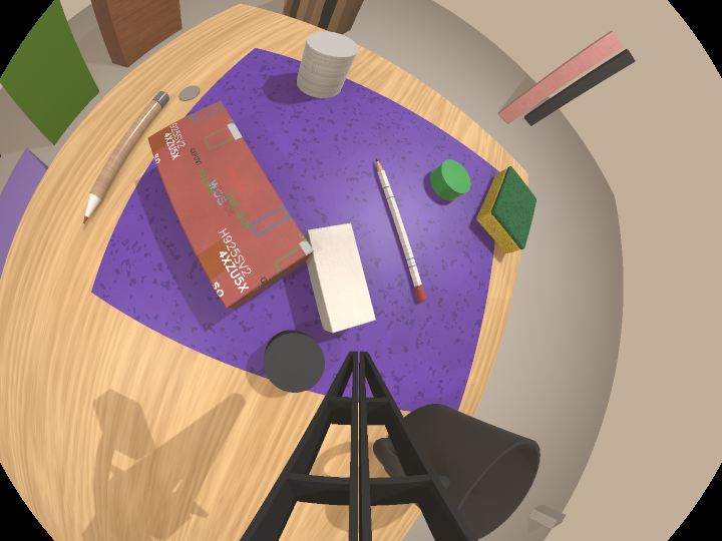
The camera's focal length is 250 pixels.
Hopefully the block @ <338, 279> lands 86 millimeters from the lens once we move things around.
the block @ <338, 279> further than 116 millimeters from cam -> yes
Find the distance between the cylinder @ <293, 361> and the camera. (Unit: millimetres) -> Somewhere near 149 millimeters.
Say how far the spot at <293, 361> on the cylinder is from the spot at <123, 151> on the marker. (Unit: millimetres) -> 225 millimeters or so.
